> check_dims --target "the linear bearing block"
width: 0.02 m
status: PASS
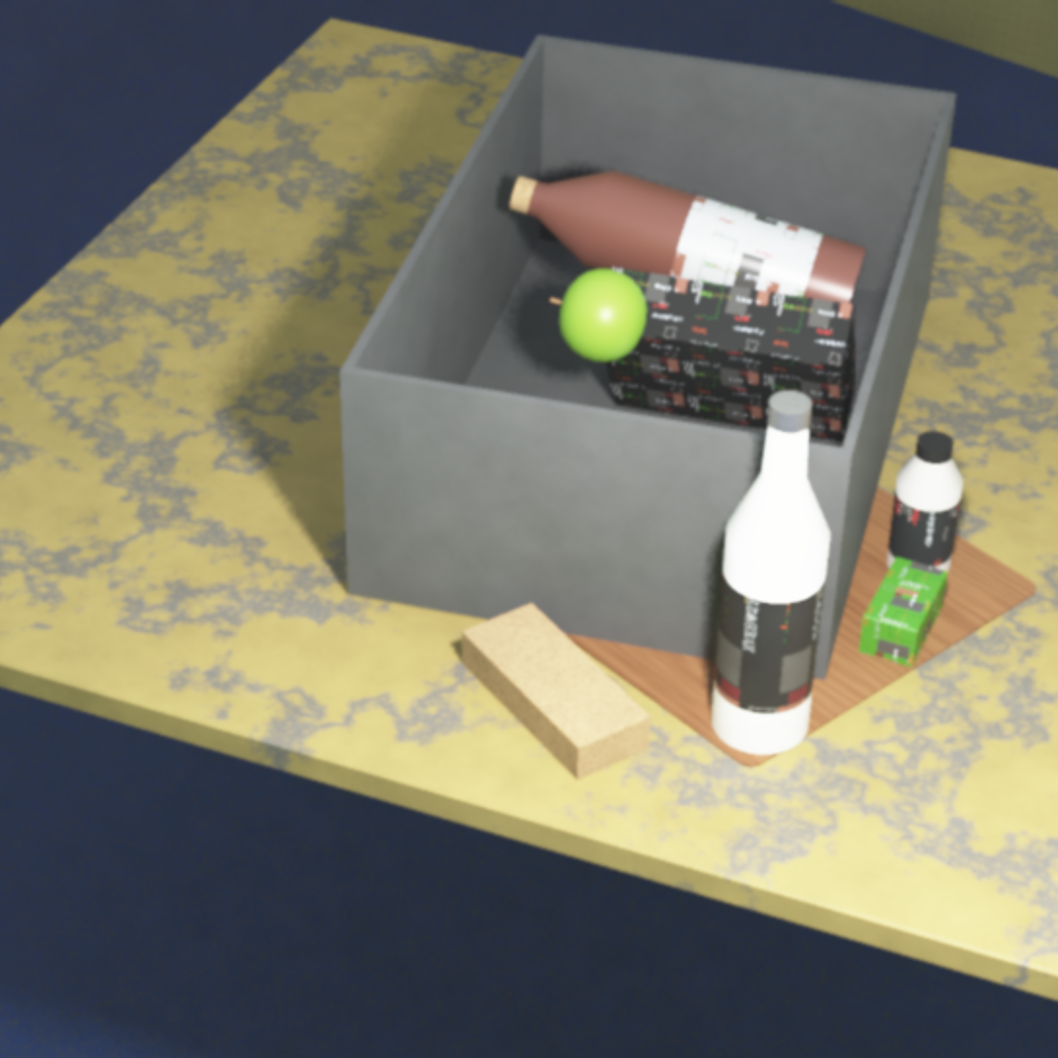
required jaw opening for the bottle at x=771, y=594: 0.07 m
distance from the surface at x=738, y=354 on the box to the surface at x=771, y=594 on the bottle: 0.36 m
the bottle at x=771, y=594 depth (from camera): 1.87 m
